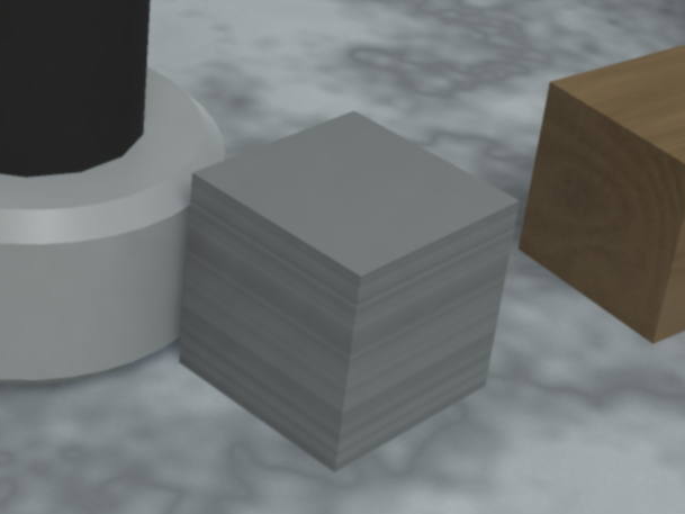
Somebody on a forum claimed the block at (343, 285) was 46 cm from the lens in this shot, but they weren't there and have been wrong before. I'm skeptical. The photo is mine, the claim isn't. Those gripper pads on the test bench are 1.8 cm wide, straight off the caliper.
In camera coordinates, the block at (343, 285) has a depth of 27.1 cm.
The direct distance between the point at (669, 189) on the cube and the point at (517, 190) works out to 6.3 cm.
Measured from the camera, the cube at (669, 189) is 31.6 cm away.
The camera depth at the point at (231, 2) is 44.1 cm.
